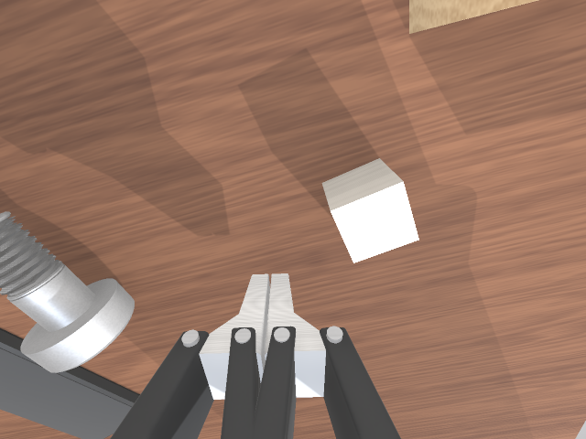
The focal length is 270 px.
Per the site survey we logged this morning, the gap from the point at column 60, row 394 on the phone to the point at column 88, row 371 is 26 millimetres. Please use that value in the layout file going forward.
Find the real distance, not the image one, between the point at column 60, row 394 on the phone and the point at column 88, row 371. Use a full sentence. In the real scene, the point at column 60, row 394 on the phone and the point at column 88, row 371 are separated by 26 millimetres, point to point.
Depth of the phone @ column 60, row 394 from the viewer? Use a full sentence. The camera sees the phone @ column 60, row 394 at a depth of 192 millimetres.
